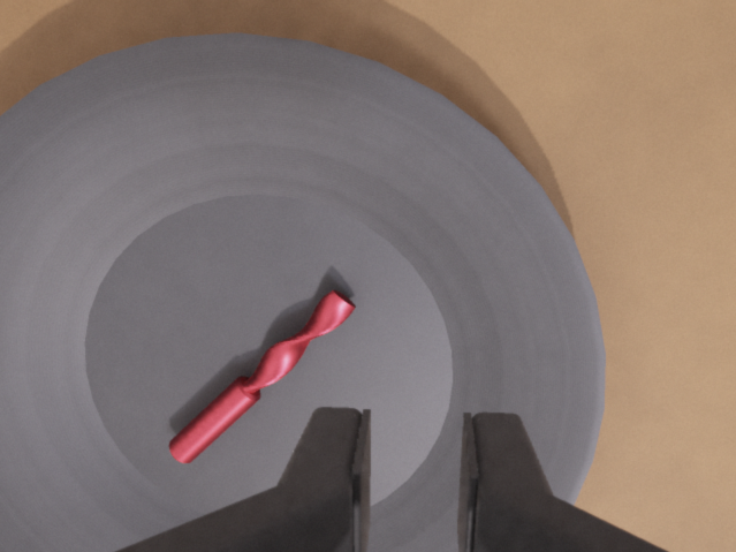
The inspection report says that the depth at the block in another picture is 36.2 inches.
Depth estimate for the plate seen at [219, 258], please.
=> 8.5 inches
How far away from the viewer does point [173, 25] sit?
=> 7.9 inches
